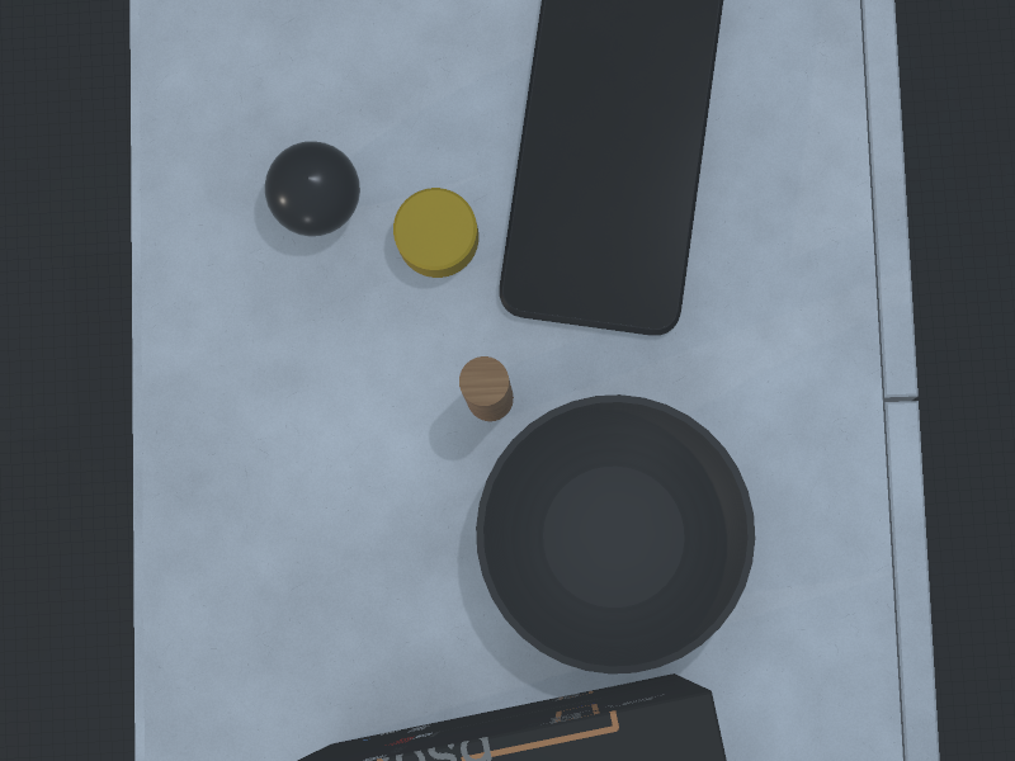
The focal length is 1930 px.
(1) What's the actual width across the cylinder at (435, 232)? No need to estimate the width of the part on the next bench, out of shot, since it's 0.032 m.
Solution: About 0.035 m.
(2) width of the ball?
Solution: 0.039 m, roughly.
